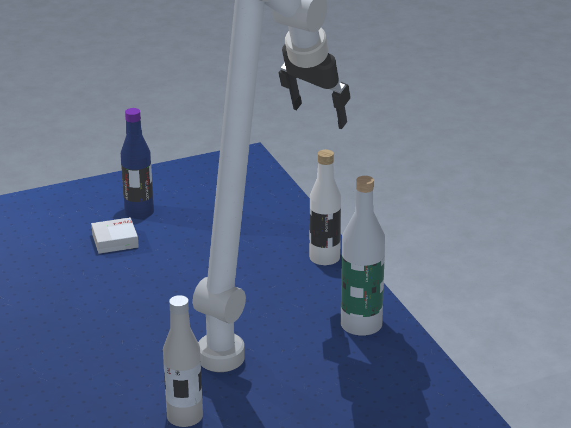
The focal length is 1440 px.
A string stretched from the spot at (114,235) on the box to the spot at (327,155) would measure 0.47 m.
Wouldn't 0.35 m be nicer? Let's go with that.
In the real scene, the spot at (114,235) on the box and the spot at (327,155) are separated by 0.47 m, point to point.
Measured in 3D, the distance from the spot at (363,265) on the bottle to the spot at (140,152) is 0.6 m.
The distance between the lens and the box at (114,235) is 2.84 m.
